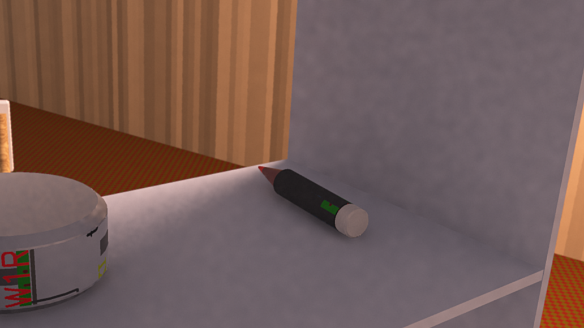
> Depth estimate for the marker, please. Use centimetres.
46.3
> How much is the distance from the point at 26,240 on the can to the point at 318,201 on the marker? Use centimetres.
17
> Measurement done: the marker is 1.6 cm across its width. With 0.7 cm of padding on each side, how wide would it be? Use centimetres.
3
